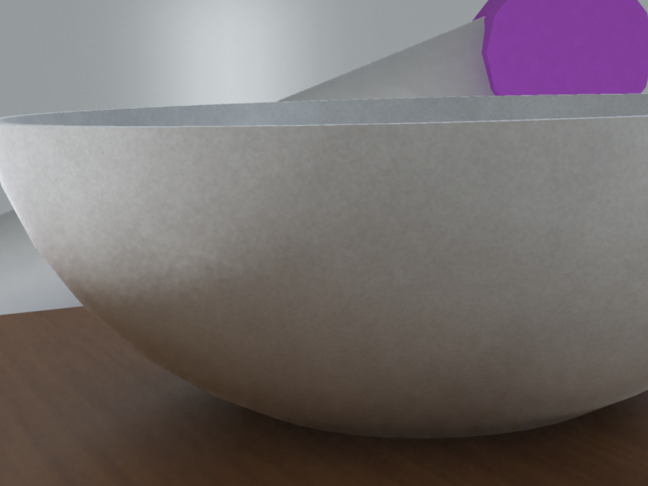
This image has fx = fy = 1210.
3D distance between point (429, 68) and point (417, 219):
23 in
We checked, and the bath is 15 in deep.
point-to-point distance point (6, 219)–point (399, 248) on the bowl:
25 in
